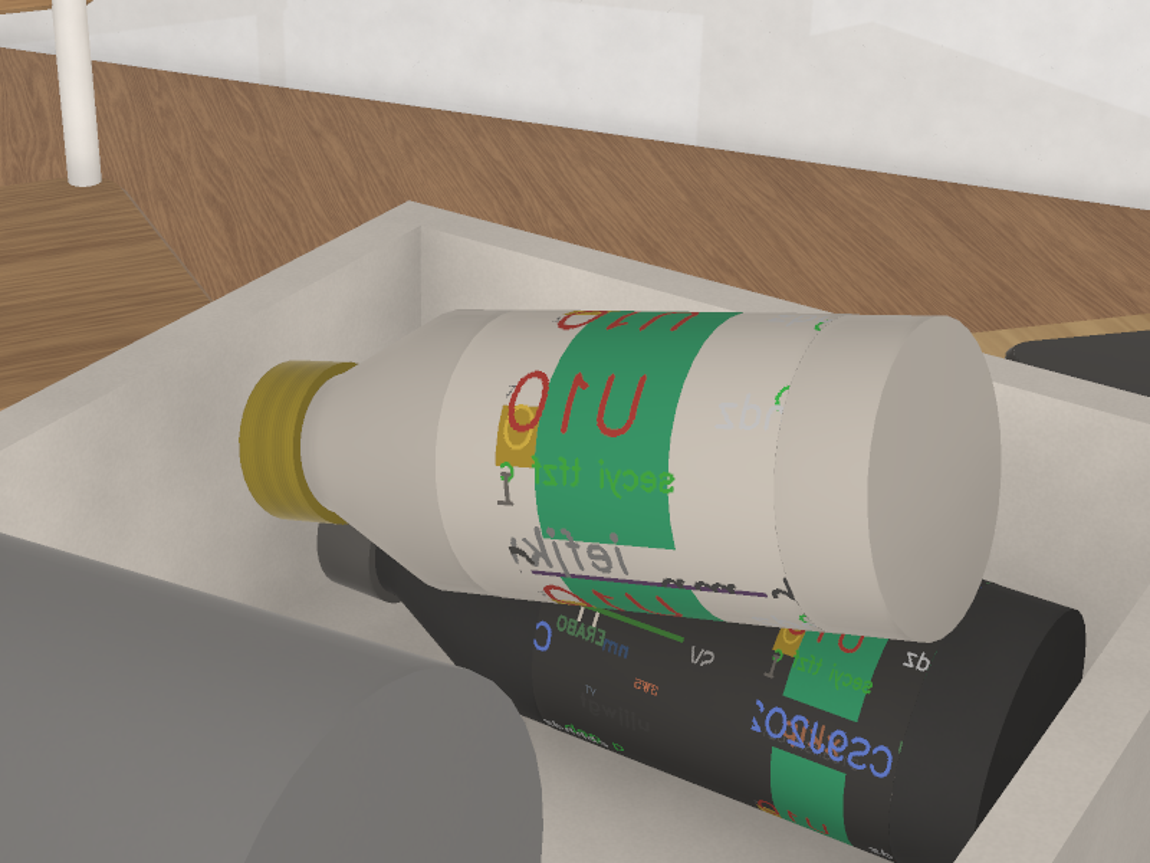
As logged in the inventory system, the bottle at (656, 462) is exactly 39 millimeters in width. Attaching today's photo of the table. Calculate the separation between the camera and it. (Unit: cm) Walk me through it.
Physical span = 3.9 cm (your figure)
Edge pixels: (605, 607), (635, 310)
Span in the image = √((635 - 605)² + (607 - 310)²) = 299 px
Focal length ≈ 2050 px
Distance from the camera = focal length · physical span / span in the image = 2050 · 3.9 / 299 = 26.7 cm
